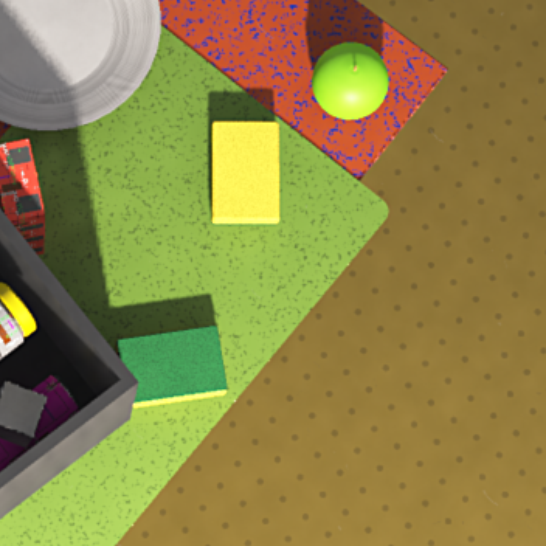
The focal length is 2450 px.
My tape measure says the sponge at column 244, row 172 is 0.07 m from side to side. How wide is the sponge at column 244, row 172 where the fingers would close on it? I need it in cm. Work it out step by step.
Real size ≈ 7.0 cm (as stated)
There's nothing to calculate: the width is 7.0 cm.
